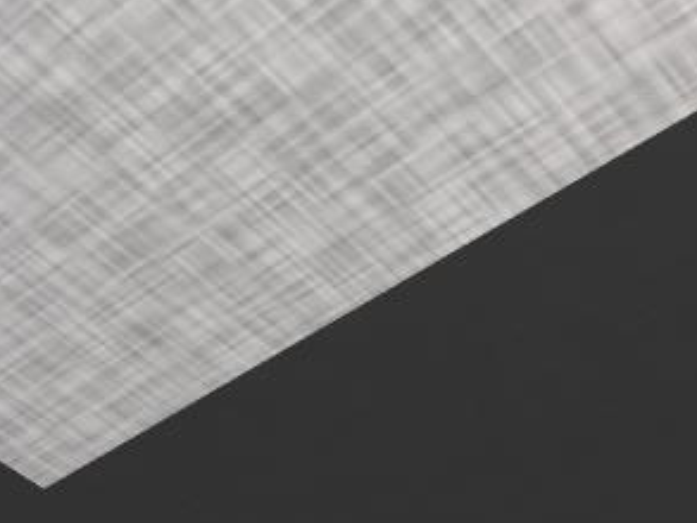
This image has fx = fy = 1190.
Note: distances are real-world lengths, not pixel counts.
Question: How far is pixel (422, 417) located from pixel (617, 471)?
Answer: 12.4 inches

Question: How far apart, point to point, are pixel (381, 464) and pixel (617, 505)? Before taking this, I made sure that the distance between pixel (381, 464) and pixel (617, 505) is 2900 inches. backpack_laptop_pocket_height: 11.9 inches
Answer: About 14.4 inches, going by the photo. Is 2900 inches a typo?

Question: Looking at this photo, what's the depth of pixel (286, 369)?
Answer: 63.2 inches

